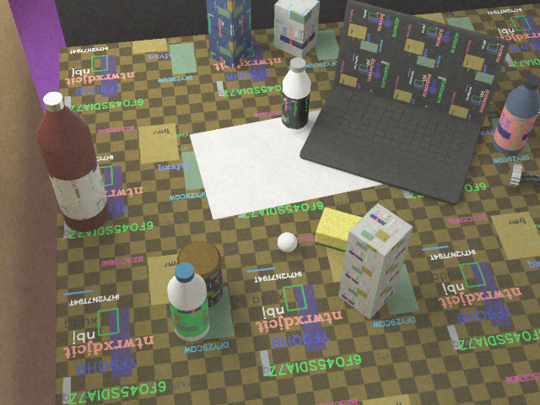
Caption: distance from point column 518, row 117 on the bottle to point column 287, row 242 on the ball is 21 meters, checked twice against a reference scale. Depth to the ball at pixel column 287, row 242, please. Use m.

1.42 meters

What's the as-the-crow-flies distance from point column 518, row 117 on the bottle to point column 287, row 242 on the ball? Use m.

That 21 meters doesn't fit this picture. I'd estimate 0.52 meters.

